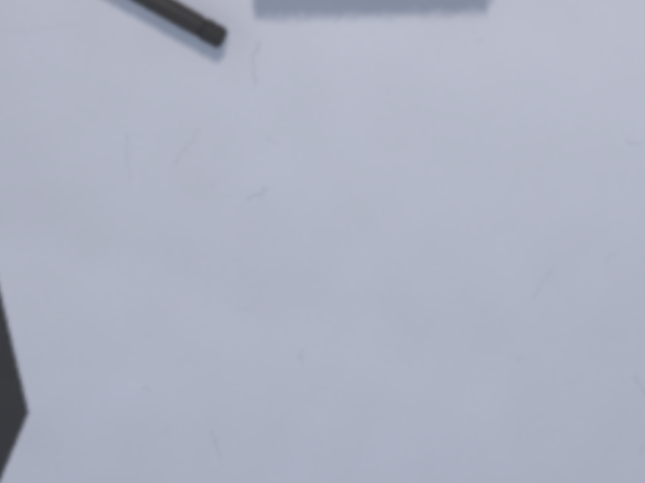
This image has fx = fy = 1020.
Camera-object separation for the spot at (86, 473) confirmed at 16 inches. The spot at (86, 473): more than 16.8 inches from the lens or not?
No.
